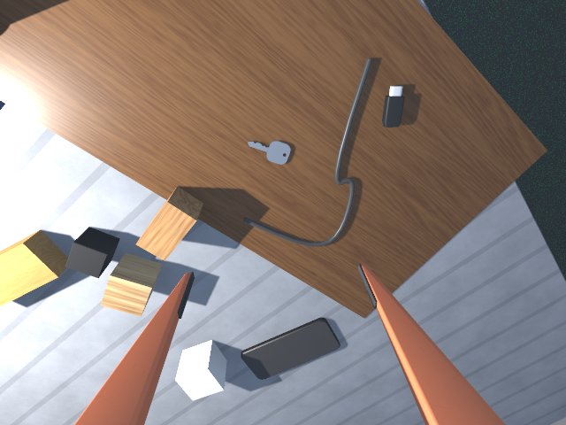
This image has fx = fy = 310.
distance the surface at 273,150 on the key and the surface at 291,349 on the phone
Approx. 31.5 centimetres.
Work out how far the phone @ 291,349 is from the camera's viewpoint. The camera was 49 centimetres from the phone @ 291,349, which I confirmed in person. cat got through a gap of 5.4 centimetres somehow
49 centimetres.
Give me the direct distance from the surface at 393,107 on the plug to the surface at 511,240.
Approx. 27.7 centimetres.
